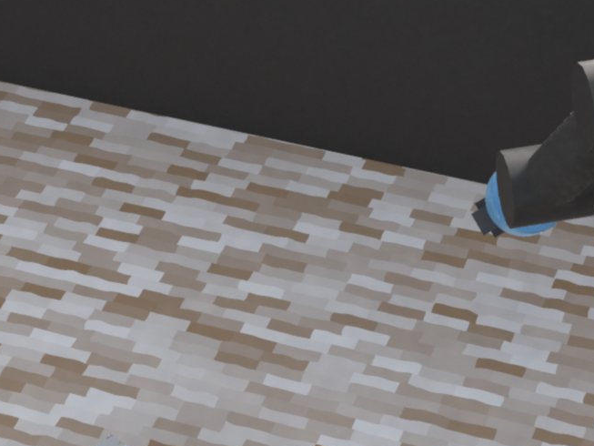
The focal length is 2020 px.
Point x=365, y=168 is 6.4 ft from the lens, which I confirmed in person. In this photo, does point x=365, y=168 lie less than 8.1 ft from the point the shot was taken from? Yes
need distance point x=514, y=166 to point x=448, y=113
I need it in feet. 1.4 ft
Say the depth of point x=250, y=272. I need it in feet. 6.1 ft
